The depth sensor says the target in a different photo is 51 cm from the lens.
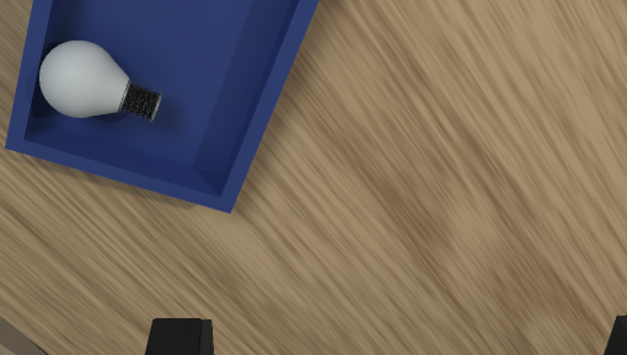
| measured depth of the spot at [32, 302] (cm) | 43.6 |
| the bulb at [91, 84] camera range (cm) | 31.7 |
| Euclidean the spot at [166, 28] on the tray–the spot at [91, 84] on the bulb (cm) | 4.6 |
